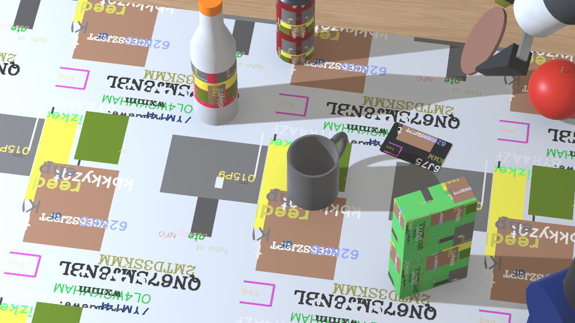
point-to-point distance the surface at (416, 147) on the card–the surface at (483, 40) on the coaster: 1 foot
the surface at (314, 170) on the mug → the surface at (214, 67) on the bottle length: 0.6 feet
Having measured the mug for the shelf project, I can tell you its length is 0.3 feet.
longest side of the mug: 0.3 feet
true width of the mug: 0.2 feet
